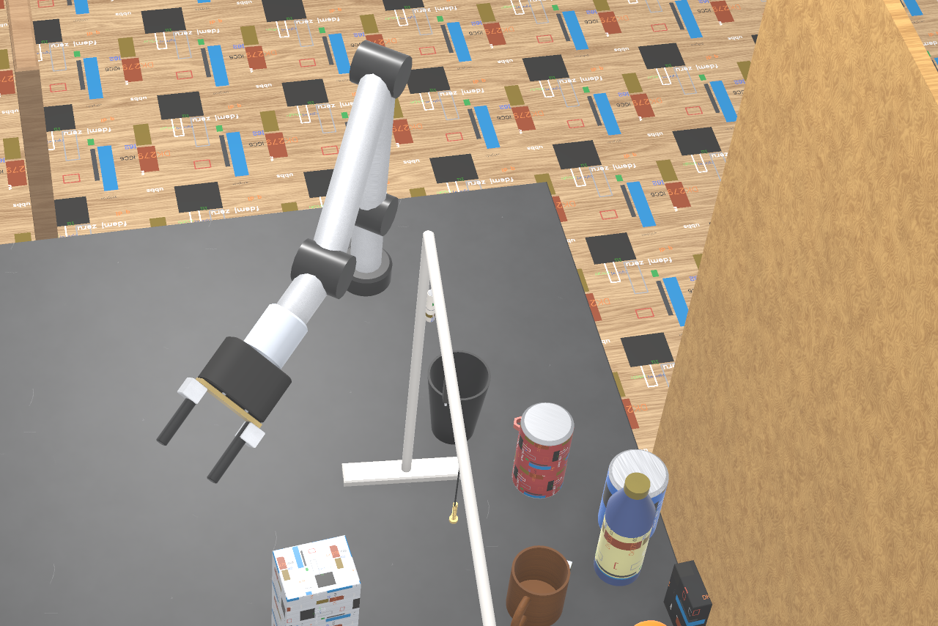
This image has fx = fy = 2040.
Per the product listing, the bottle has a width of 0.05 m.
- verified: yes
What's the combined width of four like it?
0.2 m
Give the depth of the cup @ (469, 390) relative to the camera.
2.28 m
